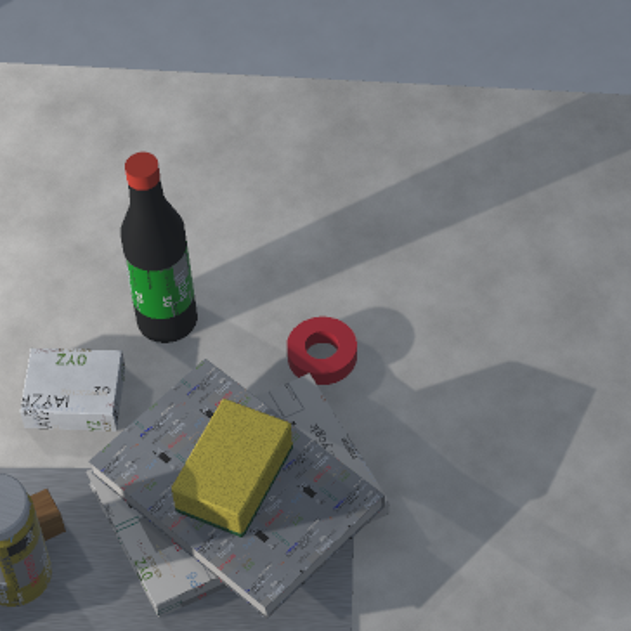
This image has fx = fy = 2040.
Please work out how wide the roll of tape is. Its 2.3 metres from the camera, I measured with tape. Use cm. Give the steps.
Depth = 230.0 cm (as stated)
Edges: (286, 351), (356, 351)
Span in the image = 356 - 286 = 70 px
Physical span = depth * span in the image / focal length = 230.0 * 70 / 2040 = 7.9 cm
